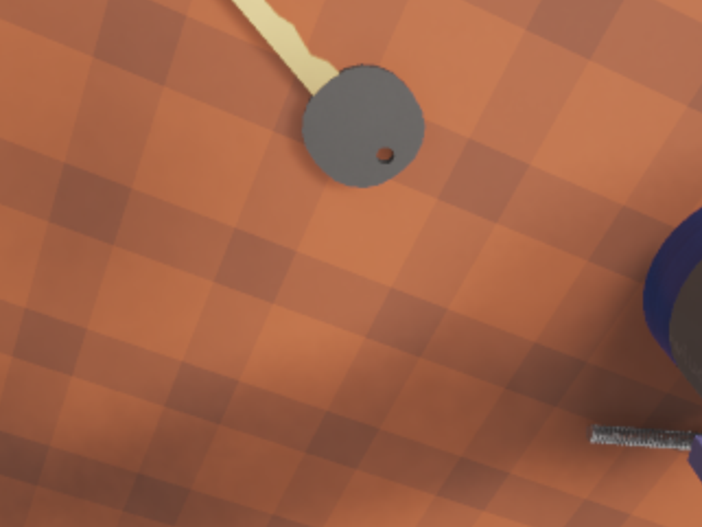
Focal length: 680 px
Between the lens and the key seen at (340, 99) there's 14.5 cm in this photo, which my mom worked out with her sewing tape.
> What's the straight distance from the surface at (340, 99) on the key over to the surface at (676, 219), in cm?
8.6 cm
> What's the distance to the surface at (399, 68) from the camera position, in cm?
14.6 cm
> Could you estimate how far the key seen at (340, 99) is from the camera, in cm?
14.5 cm
